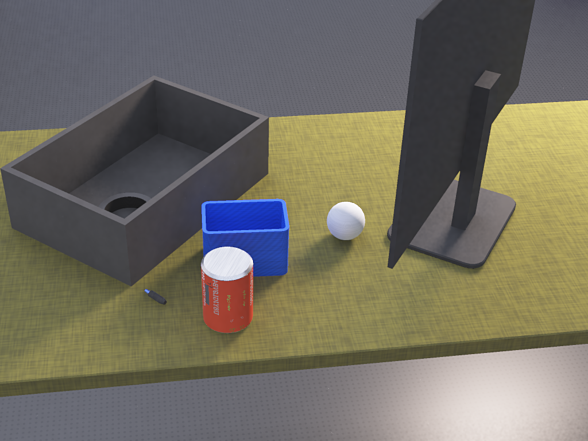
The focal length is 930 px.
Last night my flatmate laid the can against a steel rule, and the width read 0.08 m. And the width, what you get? 0.08 m
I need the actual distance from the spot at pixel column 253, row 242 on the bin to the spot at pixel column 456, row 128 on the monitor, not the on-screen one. 0.4 m
